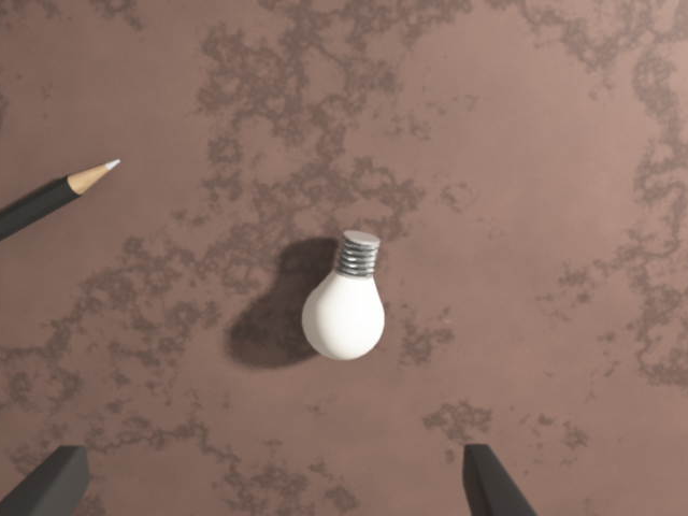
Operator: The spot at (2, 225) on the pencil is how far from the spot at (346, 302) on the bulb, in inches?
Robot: About 5 inches
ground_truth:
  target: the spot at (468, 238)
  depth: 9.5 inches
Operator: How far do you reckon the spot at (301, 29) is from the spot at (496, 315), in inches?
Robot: About 5 inches
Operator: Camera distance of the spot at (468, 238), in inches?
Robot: 9.5 inches
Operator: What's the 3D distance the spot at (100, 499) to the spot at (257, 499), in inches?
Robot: About 2.6 inches
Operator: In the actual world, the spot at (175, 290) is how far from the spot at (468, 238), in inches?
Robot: About 4.4 inches
